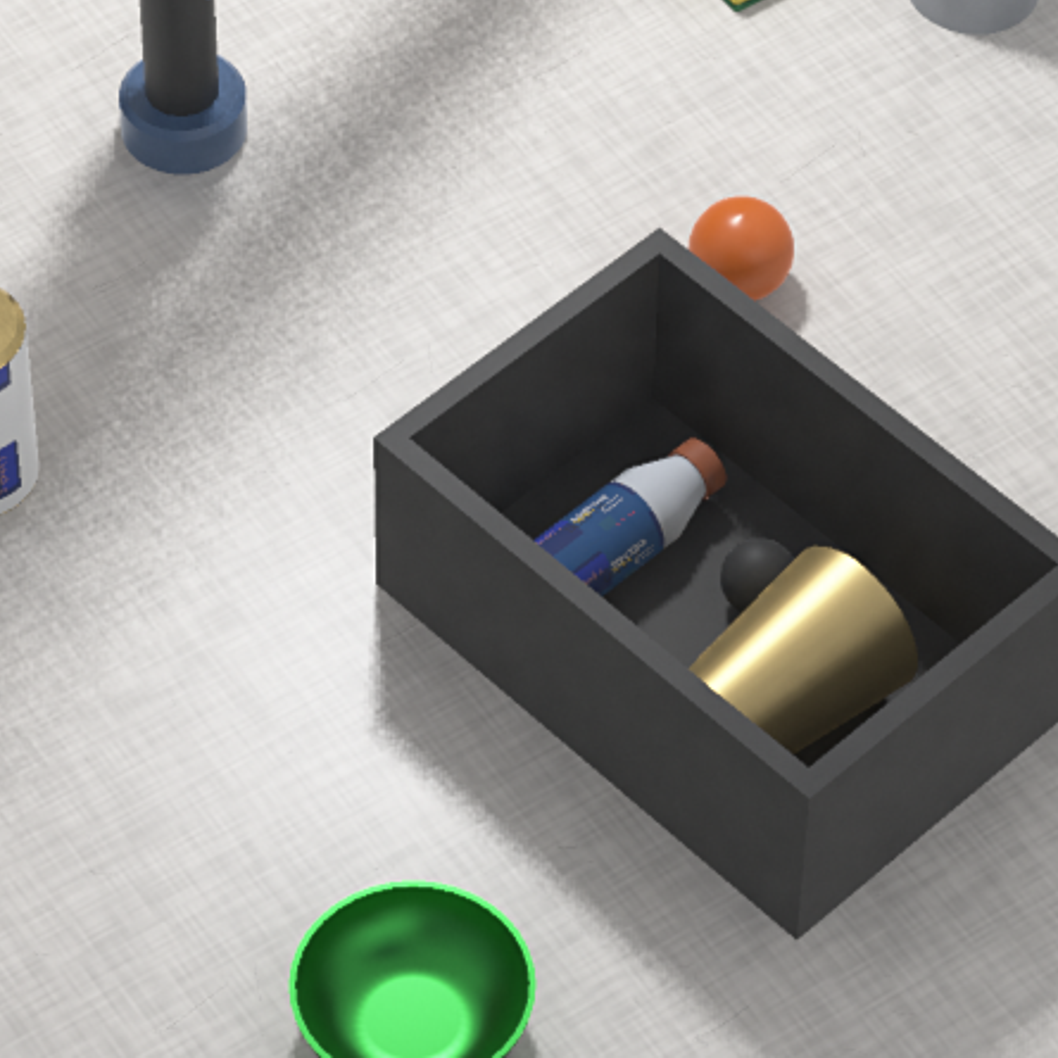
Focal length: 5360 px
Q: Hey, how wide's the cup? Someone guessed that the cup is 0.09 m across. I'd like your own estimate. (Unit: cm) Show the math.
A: Depth ≈ 262.5 cm
Endpoints: (752, 720), (883, 589)
Span in pixels = √((883 - 752)² + (720 - 589)²) = 185 px
True span = depth × span in pixels / focal length = 262.5 × 185 / 5360 = 9.1 cm
